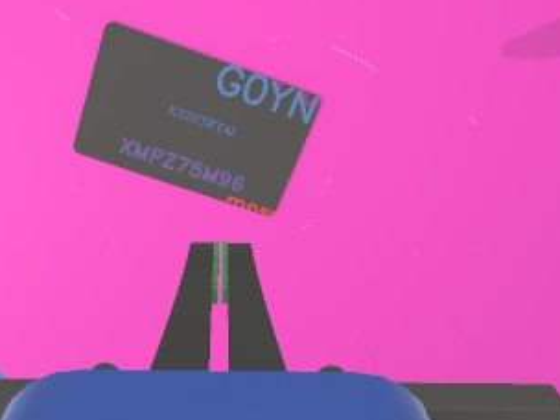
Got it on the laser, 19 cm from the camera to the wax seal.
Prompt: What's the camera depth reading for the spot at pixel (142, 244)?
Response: Approximately 22.6 cm

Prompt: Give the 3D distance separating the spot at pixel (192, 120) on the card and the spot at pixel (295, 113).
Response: Approximately 4 cm

